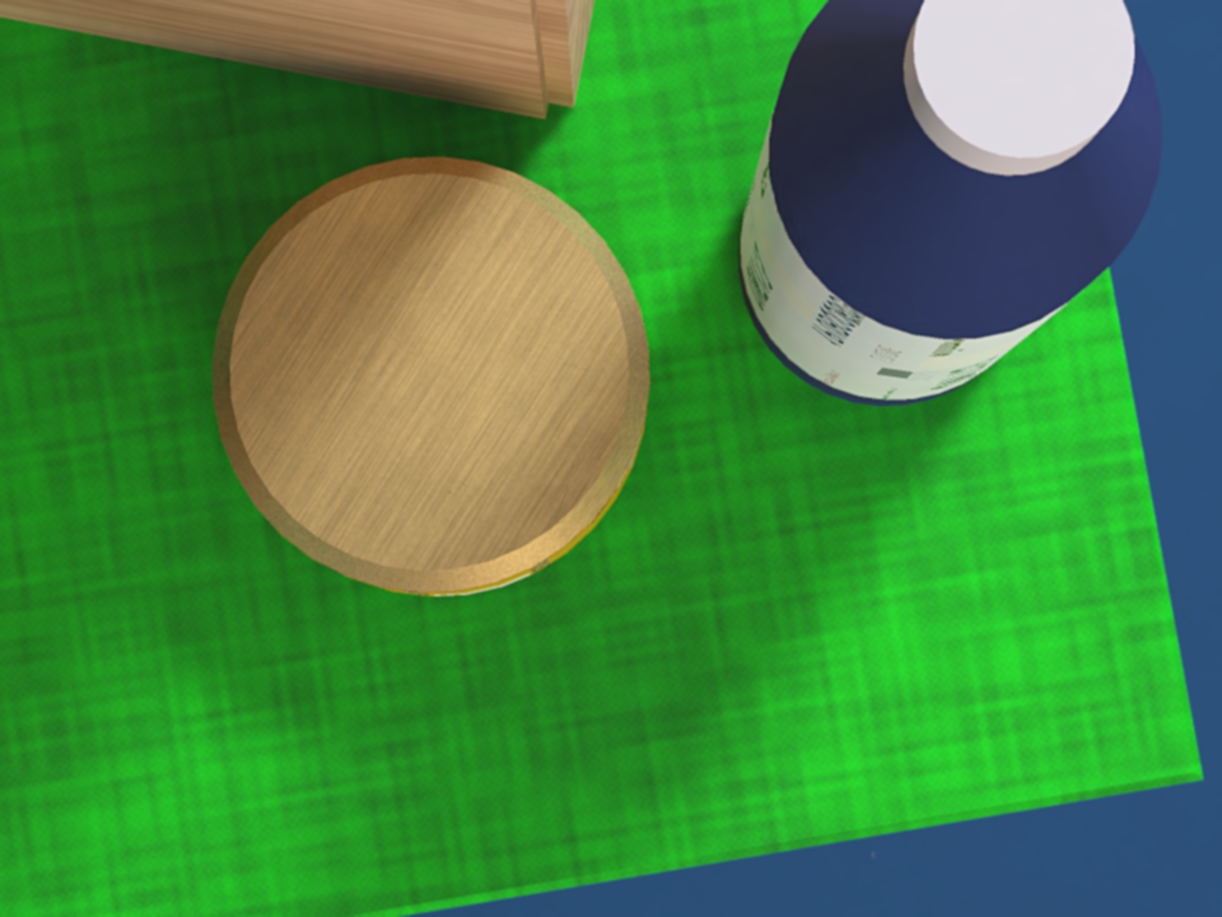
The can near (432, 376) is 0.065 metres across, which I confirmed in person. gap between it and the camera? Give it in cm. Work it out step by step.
True size: about 6.5 cm (your figure)
Opposite edges: (224, 305), (638, 444)
Size in the image = sqrt((638 - 224)^2 + (444 - 305)^2) = 437 px
Focal length: about 2710 px
Distance from the camera = focal length * true size / size in the image = 2710 * 6.5 / 437 = 40.3 cm
